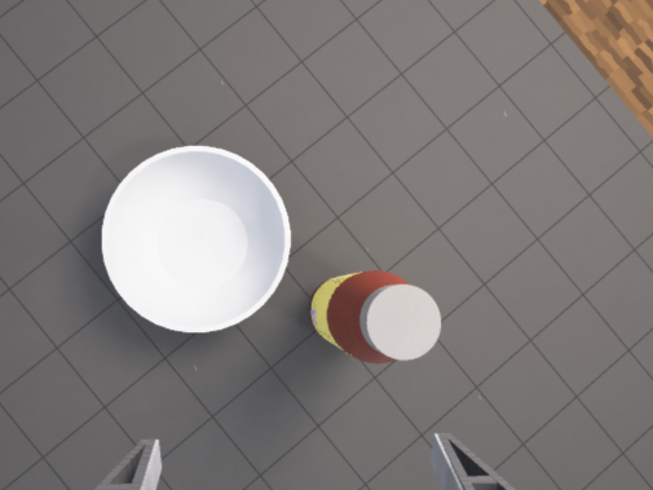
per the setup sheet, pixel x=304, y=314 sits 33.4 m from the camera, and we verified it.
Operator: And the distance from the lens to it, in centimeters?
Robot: Roughly 33.4cm. The 33.4 m figure must have the wrong number or unit.
